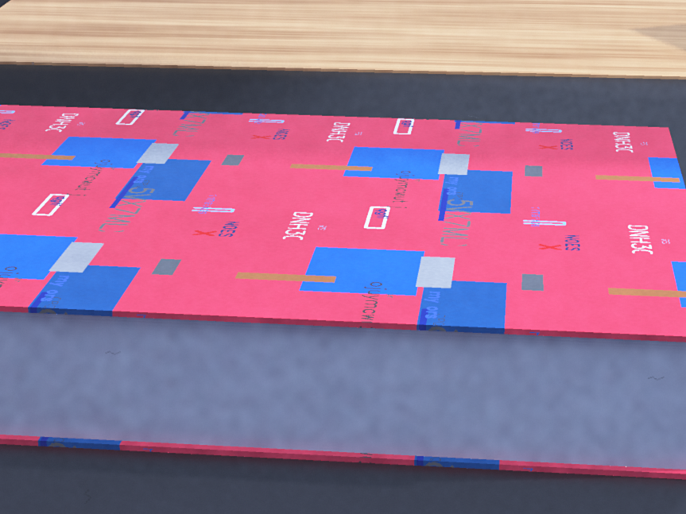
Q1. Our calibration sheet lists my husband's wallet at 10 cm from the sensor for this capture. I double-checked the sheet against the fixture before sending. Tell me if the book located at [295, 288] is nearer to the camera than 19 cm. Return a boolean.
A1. false

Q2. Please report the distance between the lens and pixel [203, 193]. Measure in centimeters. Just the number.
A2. 31

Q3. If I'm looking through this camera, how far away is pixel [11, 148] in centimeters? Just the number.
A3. 34

